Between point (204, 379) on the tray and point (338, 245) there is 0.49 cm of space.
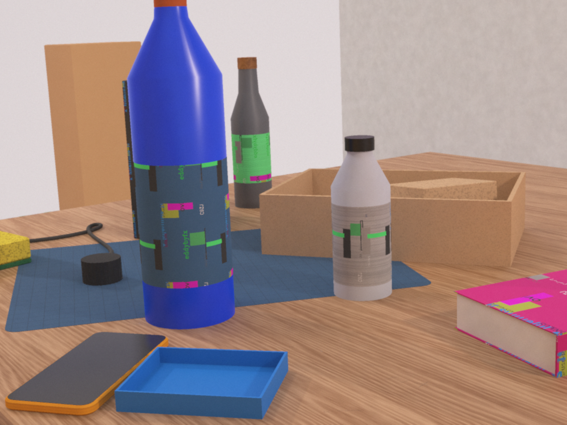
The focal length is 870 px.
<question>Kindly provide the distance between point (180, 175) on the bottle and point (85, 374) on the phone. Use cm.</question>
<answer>19.8 cm</answer>
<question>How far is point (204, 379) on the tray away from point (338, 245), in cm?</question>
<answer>I think there's been a mix-up: it looks like 24.6 cm, not 0.49 cm.</answer>
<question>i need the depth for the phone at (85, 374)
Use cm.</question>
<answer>69.9 cm</answer>
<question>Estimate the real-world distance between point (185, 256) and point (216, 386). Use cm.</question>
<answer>16.4 cm</answer>
